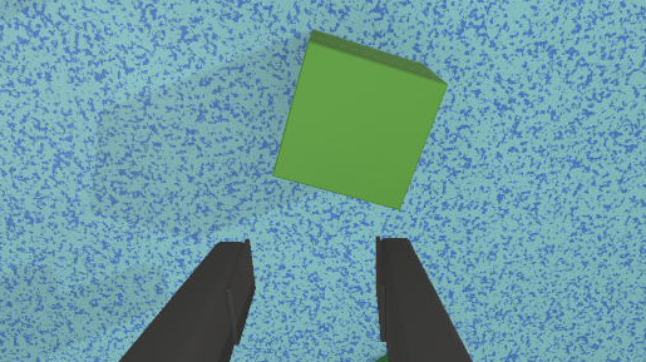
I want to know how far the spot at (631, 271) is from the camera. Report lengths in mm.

It's about 160 millimetres away.

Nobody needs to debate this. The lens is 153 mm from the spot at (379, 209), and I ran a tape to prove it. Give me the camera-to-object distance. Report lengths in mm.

The depth is 153 millimetres.

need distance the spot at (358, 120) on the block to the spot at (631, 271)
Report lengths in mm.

Straight line: 119 millimetres.

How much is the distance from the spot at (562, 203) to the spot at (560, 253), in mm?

Straight line: 19 millimetres.

